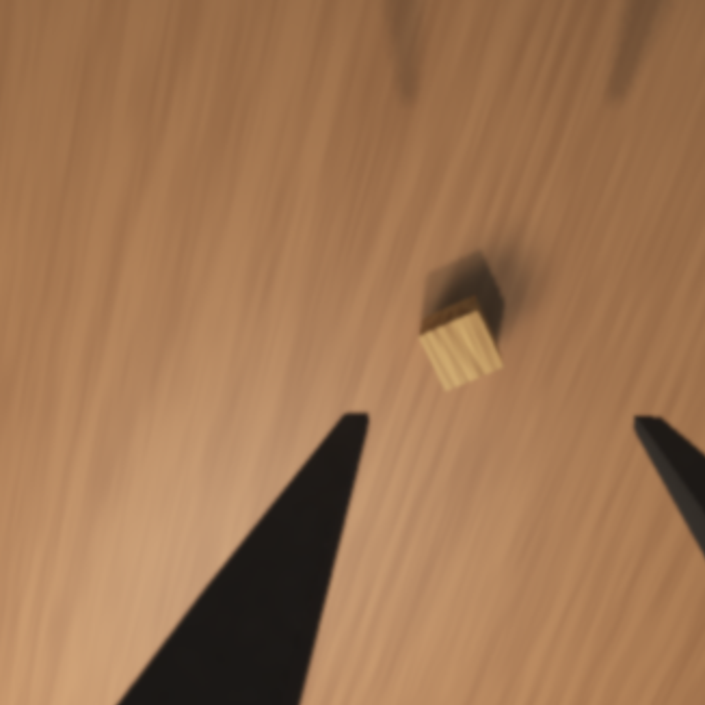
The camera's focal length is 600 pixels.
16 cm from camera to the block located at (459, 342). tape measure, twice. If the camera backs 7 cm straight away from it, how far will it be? 23 cm
